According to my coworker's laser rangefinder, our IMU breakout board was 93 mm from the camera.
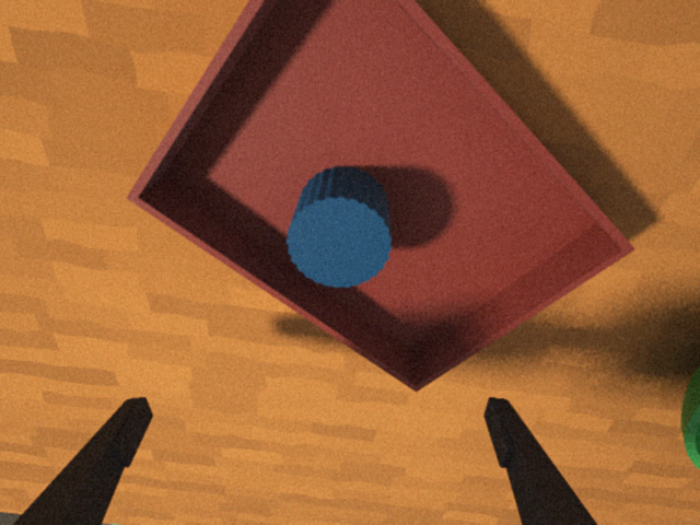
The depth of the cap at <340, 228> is 97 mm.
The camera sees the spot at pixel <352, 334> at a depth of 129 mm.
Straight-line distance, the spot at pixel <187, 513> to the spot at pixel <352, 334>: 174 mm.
